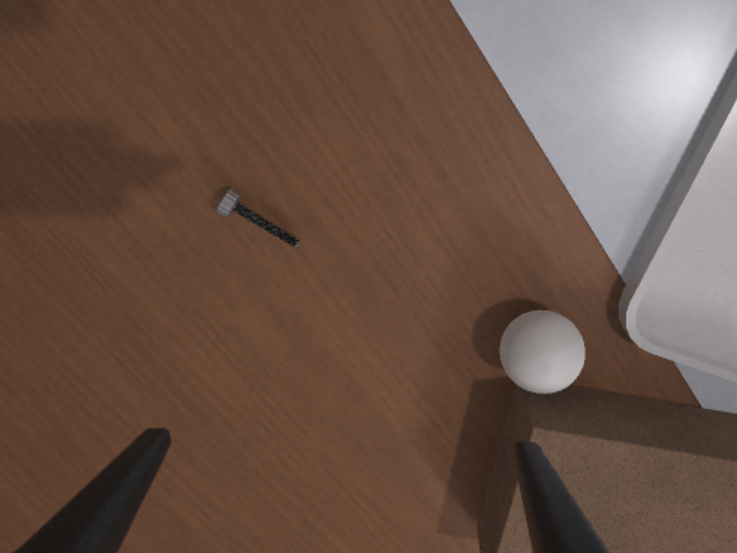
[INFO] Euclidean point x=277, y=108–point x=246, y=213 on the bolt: 7.2 centimeters
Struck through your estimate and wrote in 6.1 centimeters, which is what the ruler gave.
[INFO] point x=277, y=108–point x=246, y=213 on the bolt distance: 6.1 centimeters
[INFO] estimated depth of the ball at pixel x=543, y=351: 33.3 centimeters
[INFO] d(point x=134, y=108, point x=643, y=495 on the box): 35.9 centimeters
